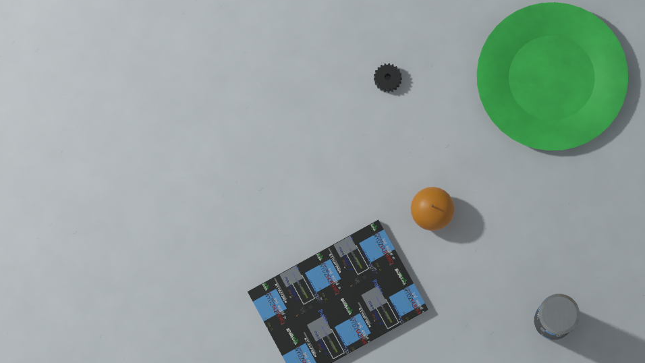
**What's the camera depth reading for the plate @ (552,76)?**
around 2.77 m

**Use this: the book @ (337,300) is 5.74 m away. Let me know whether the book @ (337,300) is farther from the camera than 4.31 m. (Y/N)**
Y

